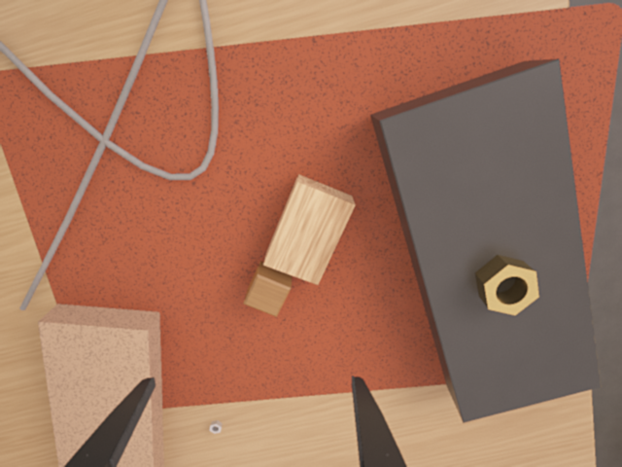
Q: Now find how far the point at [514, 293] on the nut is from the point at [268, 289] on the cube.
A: Approx. 167 millimeters
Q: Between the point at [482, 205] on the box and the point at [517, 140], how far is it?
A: Approx. 43 millimeters
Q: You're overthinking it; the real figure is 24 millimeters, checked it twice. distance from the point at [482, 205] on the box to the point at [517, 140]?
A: 24 millimeters
